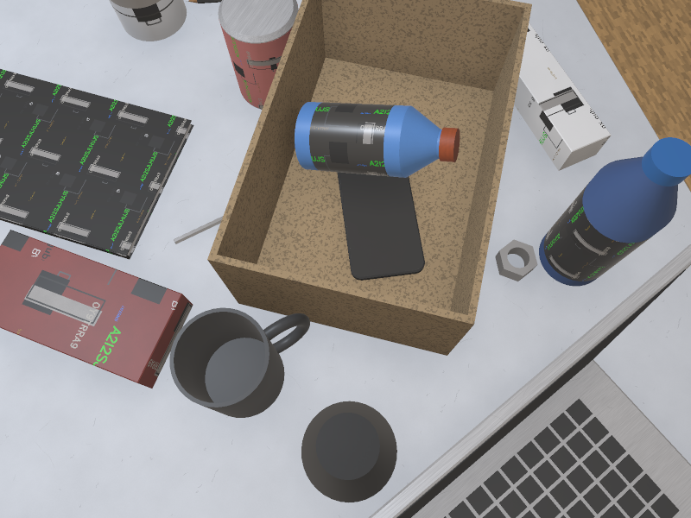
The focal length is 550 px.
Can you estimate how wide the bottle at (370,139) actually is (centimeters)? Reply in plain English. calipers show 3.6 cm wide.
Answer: 3.6 cm, as you mentioned.
